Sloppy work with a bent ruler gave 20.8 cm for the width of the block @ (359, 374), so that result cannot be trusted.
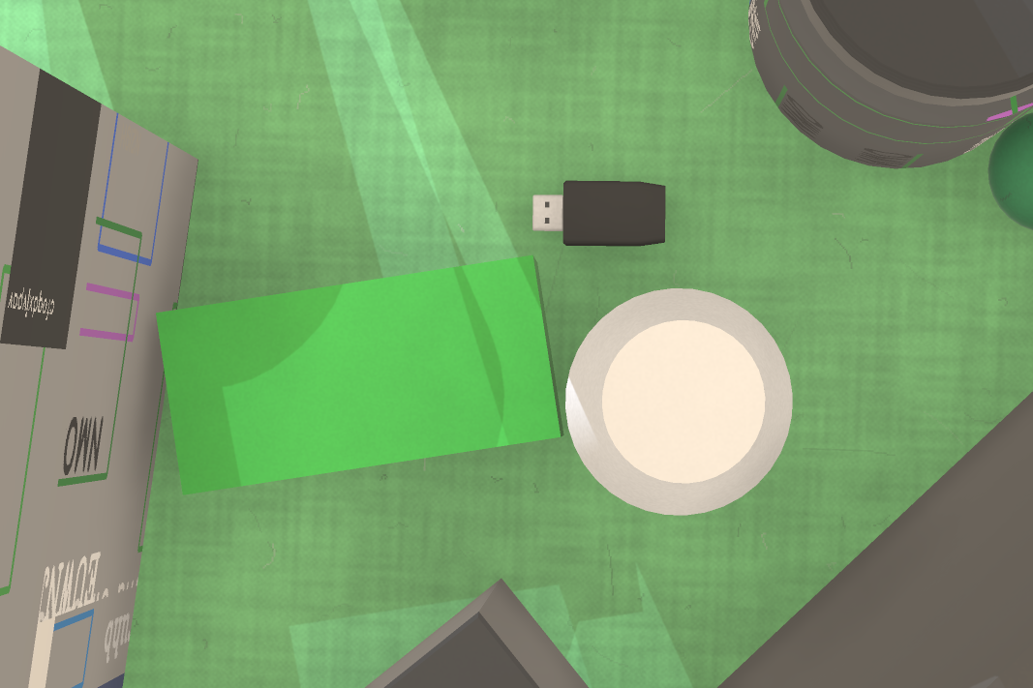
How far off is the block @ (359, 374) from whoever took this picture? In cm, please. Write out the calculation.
Physical size ≈ 4.0 cm
Edges: (345, 283), (373, 466)
Size in the image = √((373 - 345)² + (466 - 283)²) = 185 px
Focal length ≈ 2380 px
Distance from the camera = focal length × physical size / size in the image = 2380 × 4.0 / 185 = 51.5 cm
